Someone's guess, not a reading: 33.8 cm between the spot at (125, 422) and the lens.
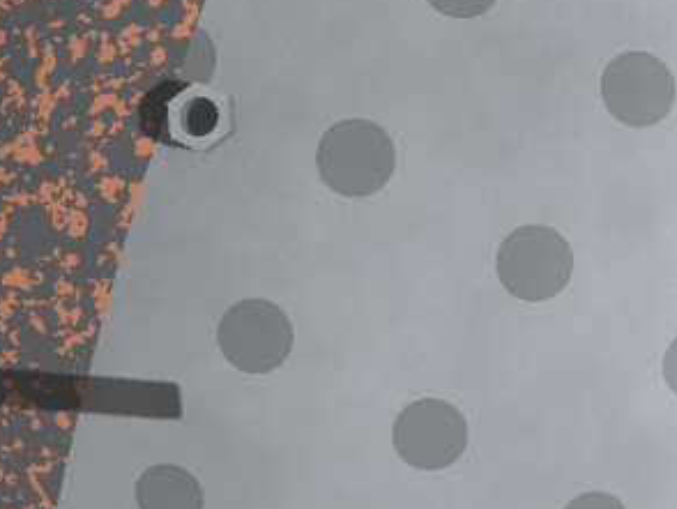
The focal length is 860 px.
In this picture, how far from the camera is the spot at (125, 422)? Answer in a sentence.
Along the camera's viewing axis, the spot at (125, 422) is 19 cm out.
